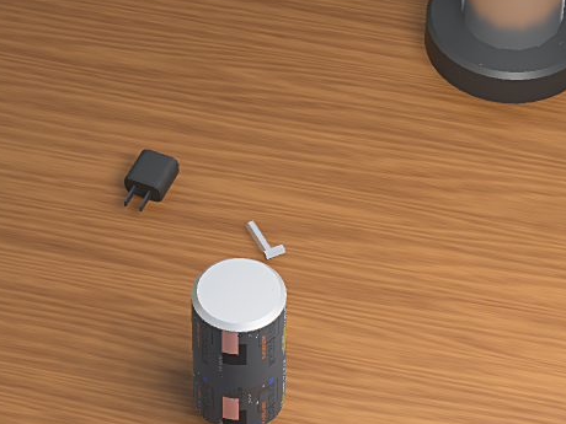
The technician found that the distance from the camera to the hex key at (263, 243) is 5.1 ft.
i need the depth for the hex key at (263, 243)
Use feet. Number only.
5.1
